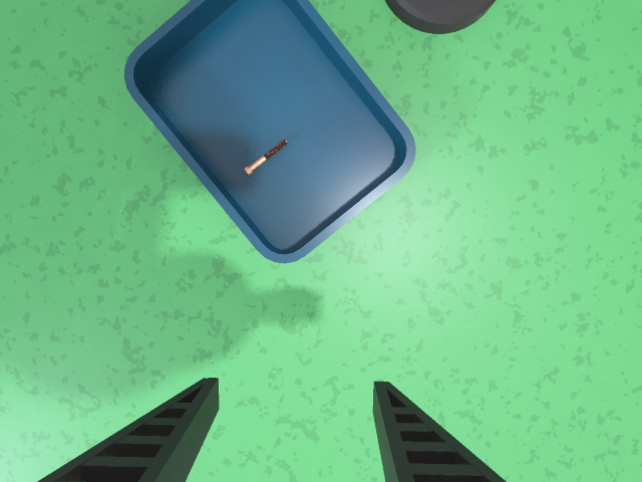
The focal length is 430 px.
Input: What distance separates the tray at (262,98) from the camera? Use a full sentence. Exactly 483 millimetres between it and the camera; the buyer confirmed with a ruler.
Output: The tray at (262,98) has a depth from the camera of 483 millimetres.
